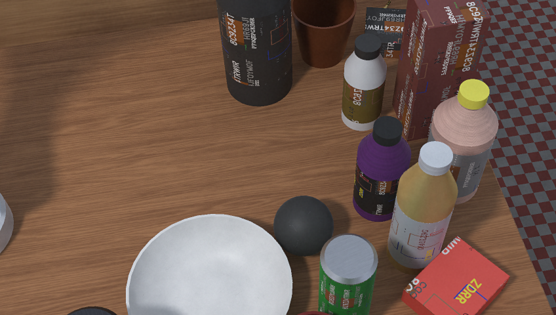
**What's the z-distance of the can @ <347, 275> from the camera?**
around 65 cm

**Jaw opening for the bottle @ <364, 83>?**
around 4.8 cm

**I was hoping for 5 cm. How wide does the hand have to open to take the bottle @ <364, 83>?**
around 4.8 cm

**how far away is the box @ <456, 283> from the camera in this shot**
around 75.7 cm

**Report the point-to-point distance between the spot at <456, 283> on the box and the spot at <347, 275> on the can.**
around 16.6 cm

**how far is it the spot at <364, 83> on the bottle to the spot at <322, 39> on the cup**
around 11.1 cm

